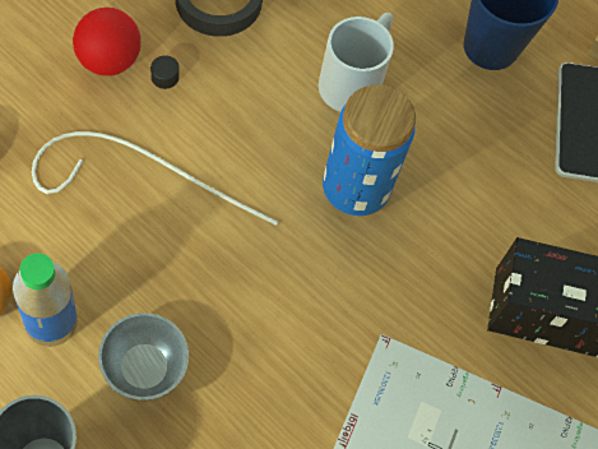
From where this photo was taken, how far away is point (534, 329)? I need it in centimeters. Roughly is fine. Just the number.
110

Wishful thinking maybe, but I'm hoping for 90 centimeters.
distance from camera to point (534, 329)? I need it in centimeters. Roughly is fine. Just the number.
110

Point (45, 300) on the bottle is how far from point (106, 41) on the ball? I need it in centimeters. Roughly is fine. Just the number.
31

